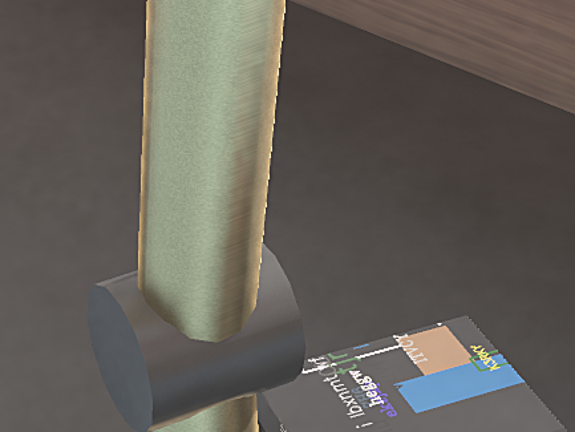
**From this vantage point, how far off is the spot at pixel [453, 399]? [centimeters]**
112.7 cm

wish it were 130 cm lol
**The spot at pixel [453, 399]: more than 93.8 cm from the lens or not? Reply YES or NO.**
YES

